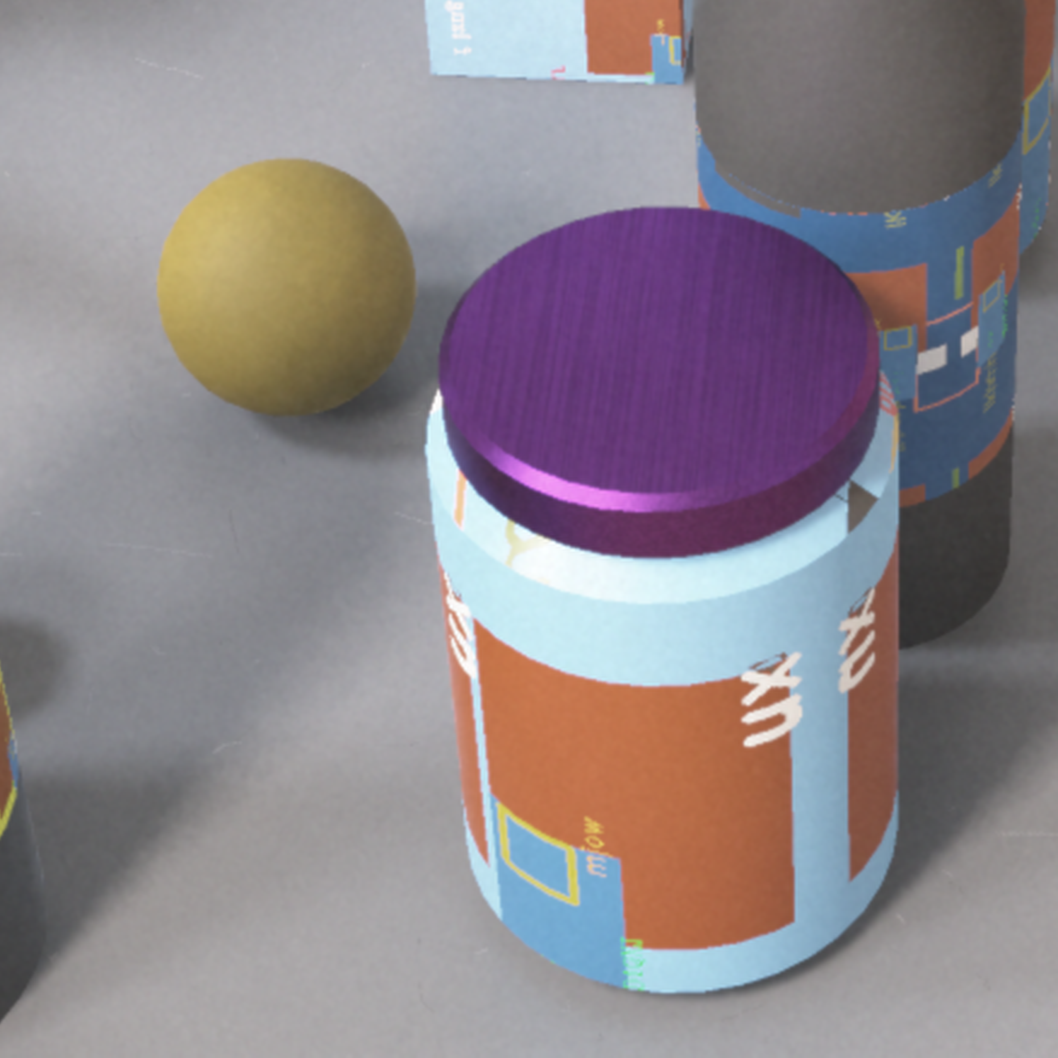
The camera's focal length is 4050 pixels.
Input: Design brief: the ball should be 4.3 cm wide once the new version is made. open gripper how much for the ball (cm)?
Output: 5.2 cm
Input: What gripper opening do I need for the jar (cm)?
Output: 7.8 cm
